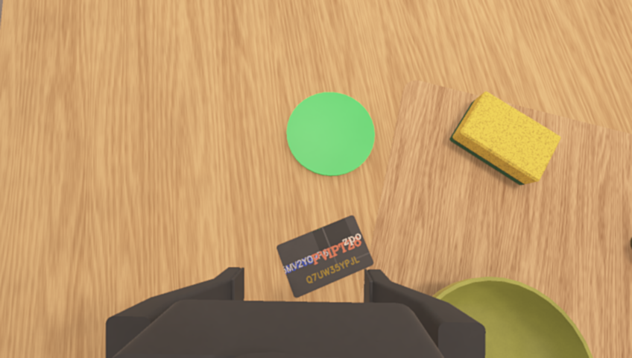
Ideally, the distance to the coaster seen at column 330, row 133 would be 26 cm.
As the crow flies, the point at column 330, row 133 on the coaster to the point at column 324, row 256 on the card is 13 cm.
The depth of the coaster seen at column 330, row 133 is 29 cm.
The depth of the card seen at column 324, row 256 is 27 cm.
